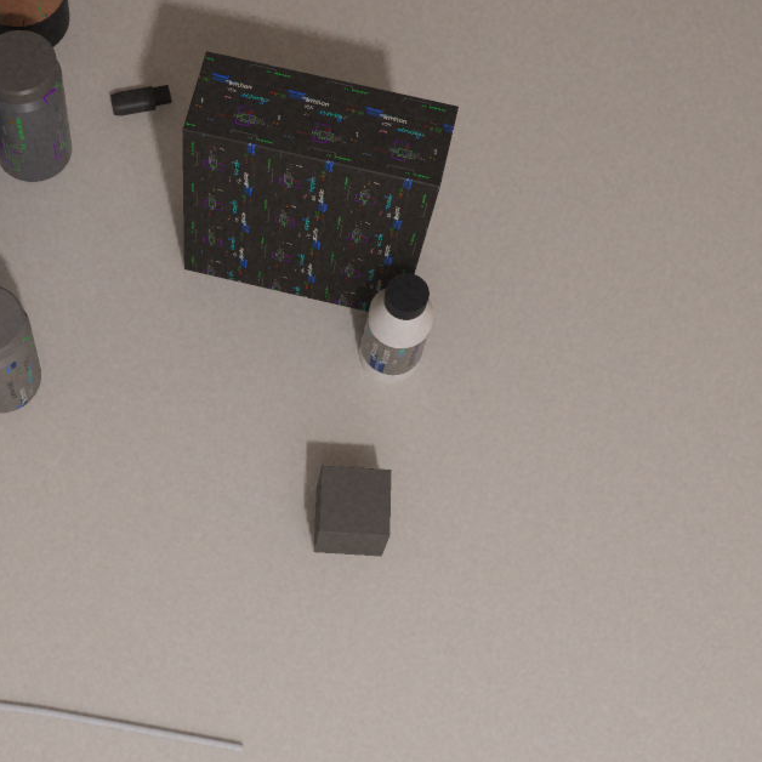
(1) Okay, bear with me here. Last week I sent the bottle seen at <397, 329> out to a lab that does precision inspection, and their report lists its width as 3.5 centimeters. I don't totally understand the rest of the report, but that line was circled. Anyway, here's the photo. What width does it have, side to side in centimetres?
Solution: 3.5 centimeters wide.
